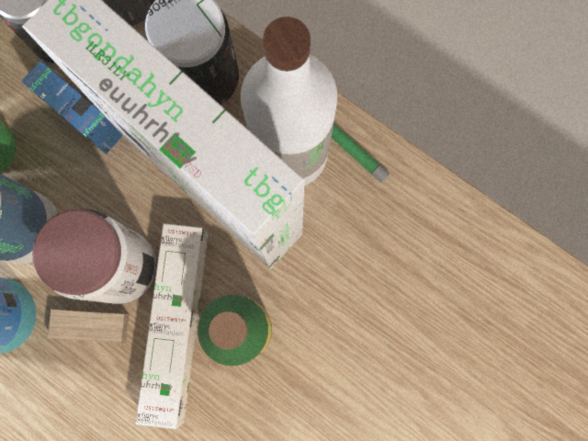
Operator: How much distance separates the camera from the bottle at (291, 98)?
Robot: 521 millimeters
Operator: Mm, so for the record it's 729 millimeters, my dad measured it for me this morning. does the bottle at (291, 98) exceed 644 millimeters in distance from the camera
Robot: yes
